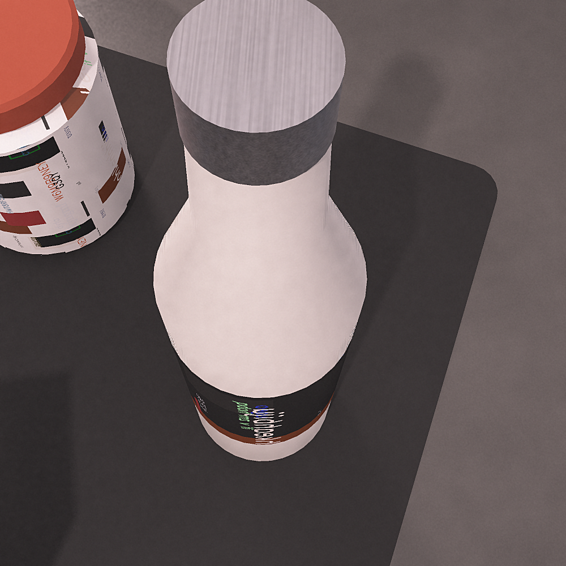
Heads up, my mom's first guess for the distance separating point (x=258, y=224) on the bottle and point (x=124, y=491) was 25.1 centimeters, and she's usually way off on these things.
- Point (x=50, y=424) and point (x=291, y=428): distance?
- 12.1 centimeters
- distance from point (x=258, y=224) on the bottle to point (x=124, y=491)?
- 20.9 centimeters
